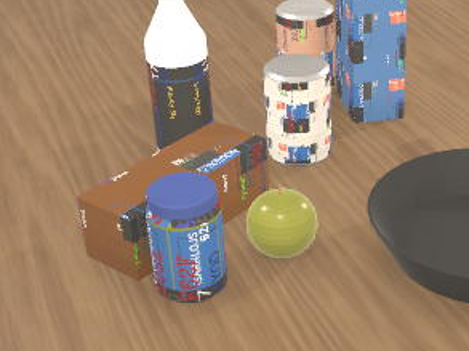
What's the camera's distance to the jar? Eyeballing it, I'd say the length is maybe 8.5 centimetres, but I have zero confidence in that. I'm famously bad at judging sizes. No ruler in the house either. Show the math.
Real size: about 11.6 cm
Edge pixels: (180, 174), (191, 301)
Size in pixels = sqrt((191 - 180)^2 + (301 - 174)^2) = 127 px
Focal length: about 950 px
Distance = focal length * real size / size in pixels = 950 * 11.6 / 127 = 86.8 cm
